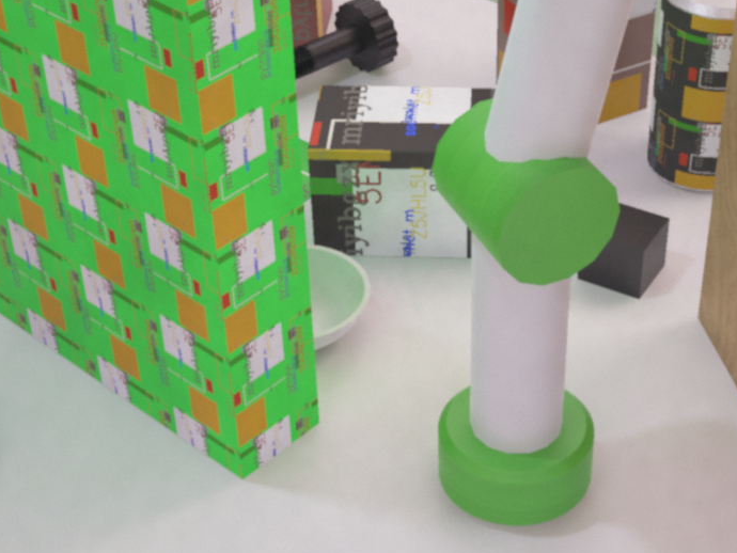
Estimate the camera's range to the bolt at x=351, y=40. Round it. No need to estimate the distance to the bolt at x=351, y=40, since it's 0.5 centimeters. That 0.5 centimeters doesn't fit this picture. I'd estimate 102 centimeters.
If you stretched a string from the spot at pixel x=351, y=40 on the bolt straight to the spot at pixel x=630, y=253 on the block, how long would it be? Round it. My estimate is 28 centimeters.
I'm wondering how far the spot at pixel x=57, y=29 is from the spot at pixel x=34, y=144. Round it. Approximately 8 centimeters.
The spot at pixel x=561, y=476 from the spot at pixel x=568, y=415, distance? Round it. The distance is about 4 centimeters.
